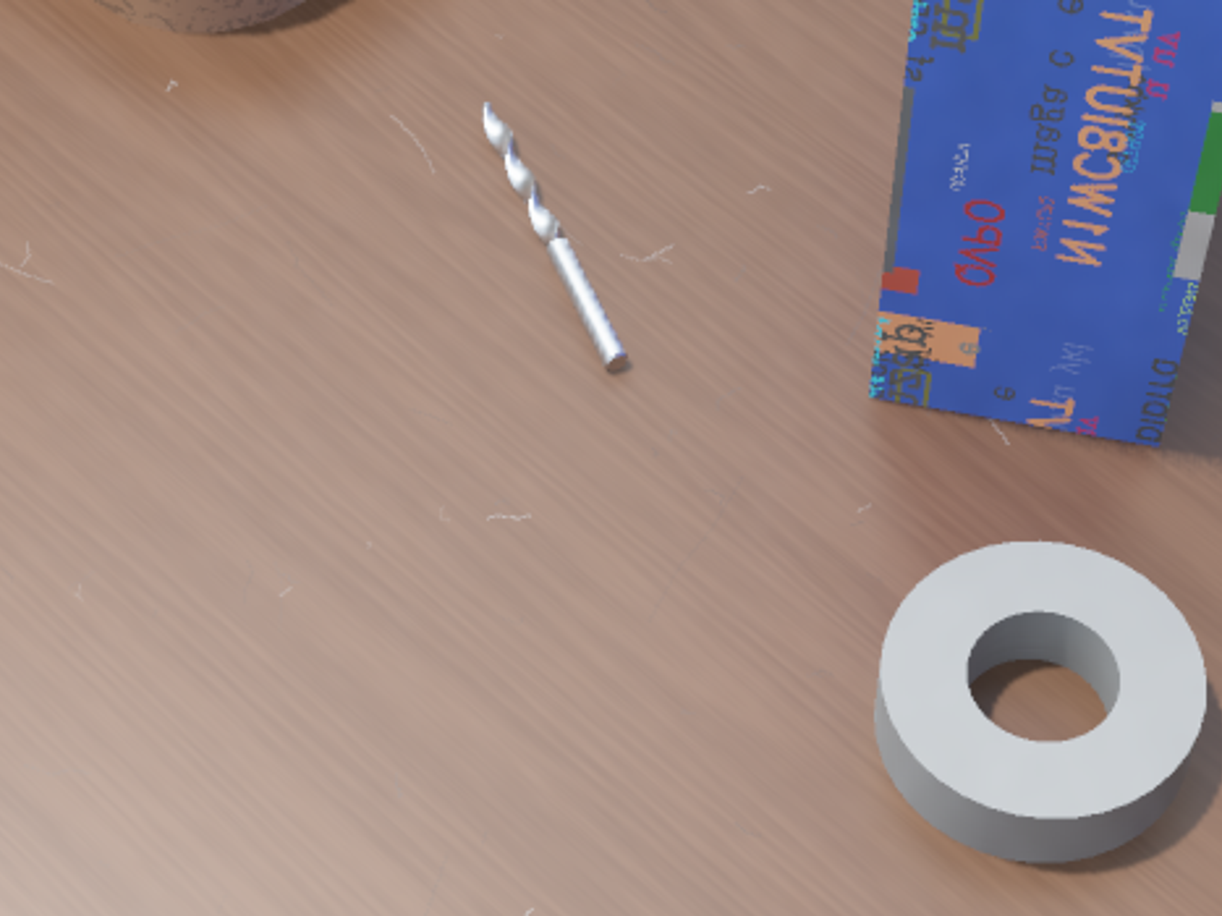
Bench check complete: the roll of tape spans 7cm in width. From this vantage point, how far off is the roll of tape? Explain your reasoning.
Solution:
True size = 7.0 cm (as stated)
Endpoints: (883, 663), (1193, 740)
Apparent size = sqrt((1193 - 883)**2 + (740 - 663)**2) = 319 px
Focal length ~ 3290 px
Depth = focal length * true size / apparent size = 3290 * 7.0 / 319 = 72.2 cm
